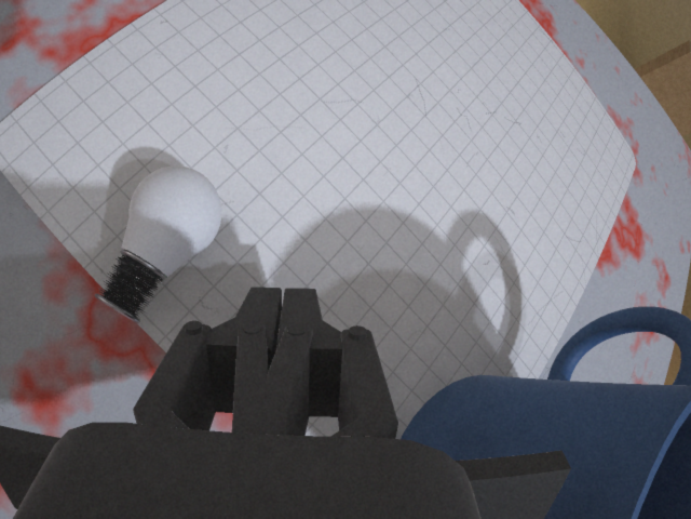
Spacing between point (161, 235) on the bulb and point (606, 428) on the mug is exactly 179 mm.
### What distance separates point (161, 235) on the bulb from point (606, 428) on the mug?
179 mm.

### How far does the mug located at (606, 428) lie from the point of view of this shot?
139 mm.

